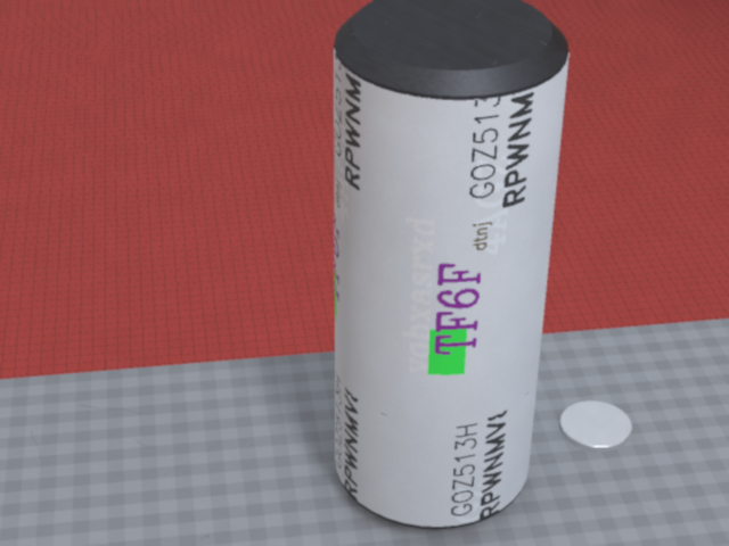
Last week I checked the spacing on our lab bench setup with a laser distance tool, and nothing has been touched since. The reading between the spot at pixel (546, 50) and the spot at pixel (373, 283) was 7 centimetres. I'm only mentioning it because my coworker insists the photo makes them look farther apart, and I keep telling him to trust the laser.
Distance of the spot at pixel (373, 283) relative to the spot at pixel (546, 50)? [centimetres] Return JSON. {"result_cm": 7}
